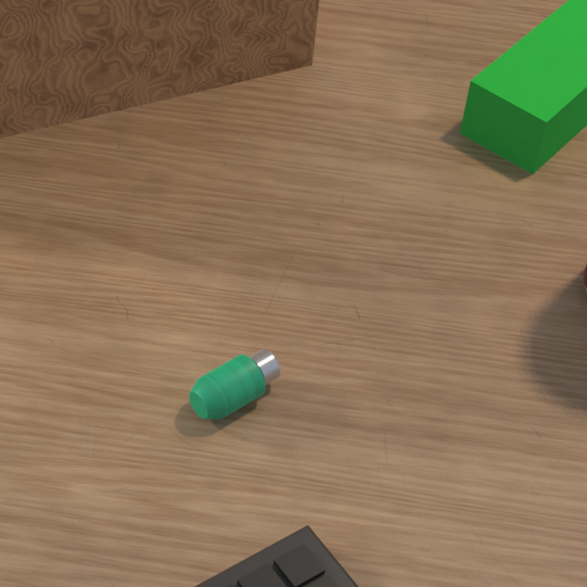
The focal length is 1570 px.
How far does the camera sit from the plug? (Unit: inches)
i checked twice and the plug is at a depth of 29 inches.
You said it's 29 inches.
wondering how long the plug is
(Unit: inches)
2 inches.
